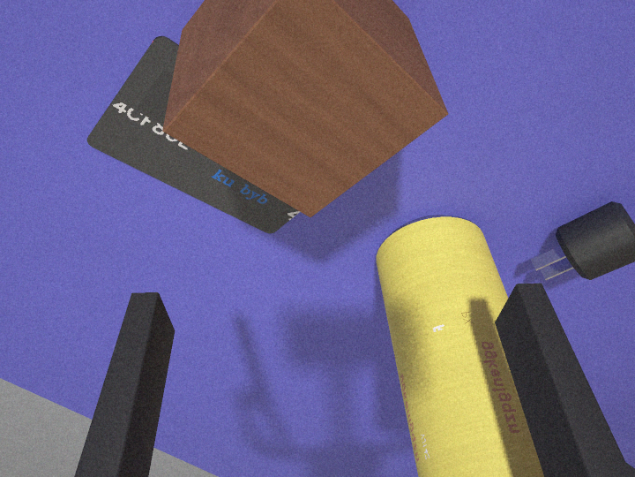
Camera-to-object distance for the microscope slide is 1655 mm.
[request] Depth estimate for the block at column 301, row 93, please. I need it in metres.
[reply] 0.107
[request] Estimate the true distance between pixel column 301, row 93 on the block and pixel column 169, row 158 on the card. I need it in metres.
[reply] 0.09
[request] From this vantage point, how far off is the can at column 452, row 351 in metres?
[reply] 0.175
